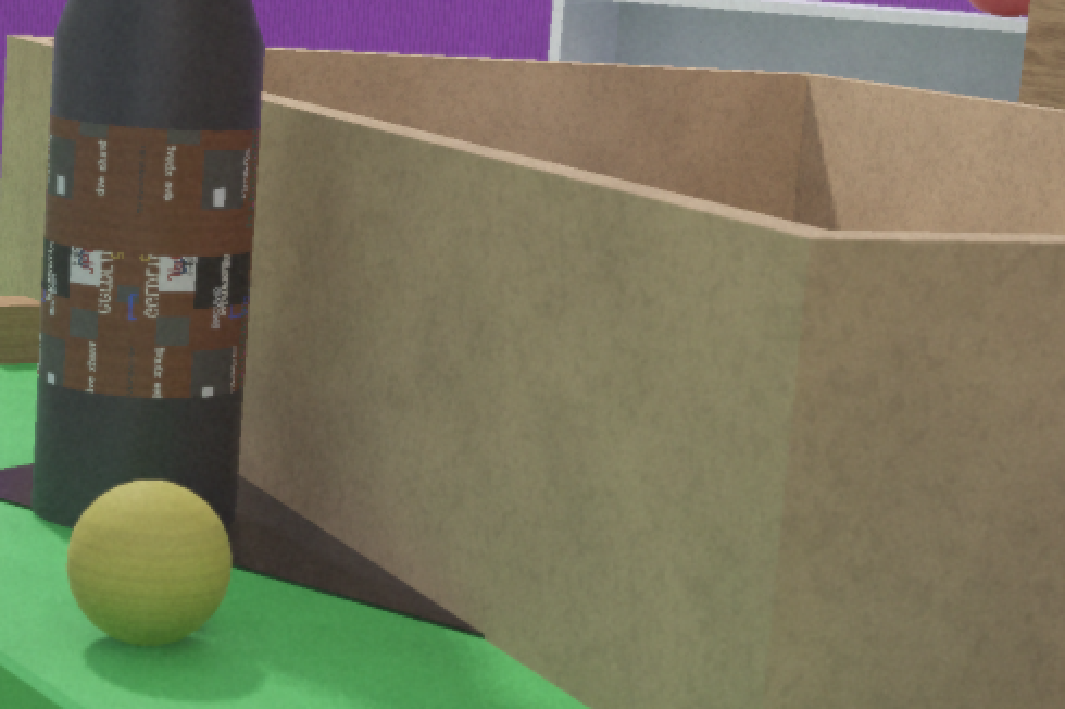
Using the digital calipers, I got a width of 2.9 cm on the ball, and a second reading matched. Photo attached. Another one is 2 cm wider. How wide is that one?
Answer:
4.9 cm.
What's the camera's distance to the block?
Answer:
70.4 cm.
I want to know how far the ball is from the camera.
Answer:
42.9 cm.
